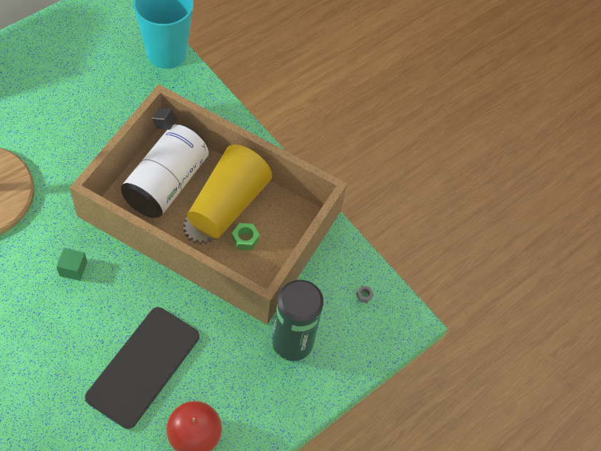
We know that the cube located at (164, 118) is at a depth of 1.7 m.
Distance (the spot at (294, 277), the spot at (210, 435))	0.336 m.
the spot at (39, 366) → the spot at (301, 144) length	1.724 m.
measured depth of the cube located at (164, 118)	1.7 m.
